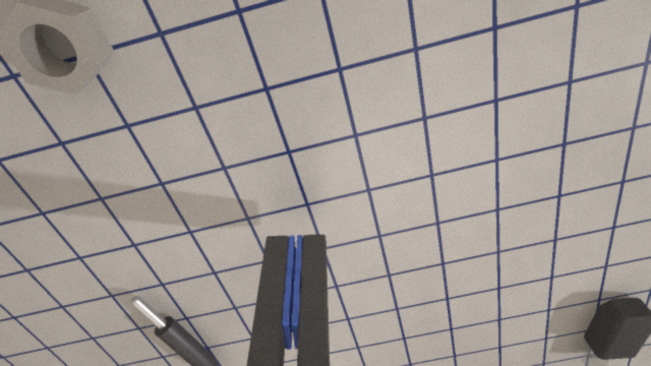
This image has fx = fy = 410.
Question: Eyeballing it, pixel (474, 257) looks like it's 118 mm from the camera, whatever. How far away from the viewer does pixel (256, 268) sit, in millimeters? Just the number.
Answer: 153

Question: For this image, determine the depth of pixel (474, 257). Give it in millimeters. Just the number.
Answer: 156

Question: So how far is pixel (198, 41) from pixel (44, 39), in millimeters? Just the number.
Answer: 39

